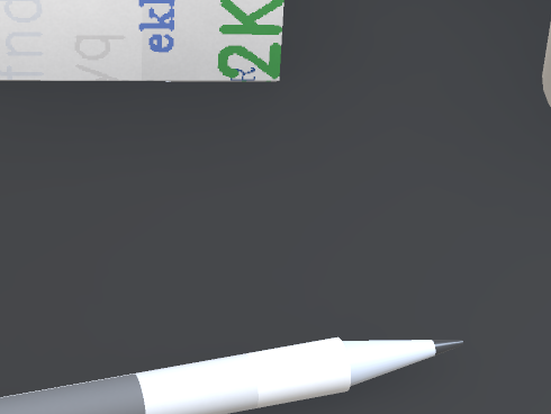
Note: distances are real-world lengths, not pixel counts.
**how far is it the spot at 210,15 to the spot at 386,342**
96 mm.

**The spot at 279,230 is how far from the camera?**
426 mm.

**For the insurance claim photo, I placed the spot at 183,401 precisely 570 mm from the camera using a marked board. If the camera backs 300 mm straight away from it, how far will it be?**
870 mm.

